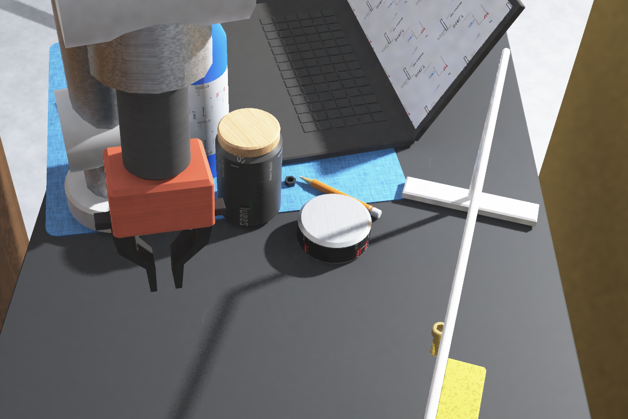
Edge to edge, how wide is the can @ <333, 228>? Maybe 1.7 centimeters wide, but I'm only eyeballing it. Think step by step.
Distance ≈ 101.5 cm
Edge pixels: (297, 225), (370, 231)
Size in the image = √((370 - 297)² + (231 - 225)²) = 73 px
Focal length ≈ 900 px
Real size = distance · size in the image / focal length = 101.5 · 73 / 900 = 8.2 cm
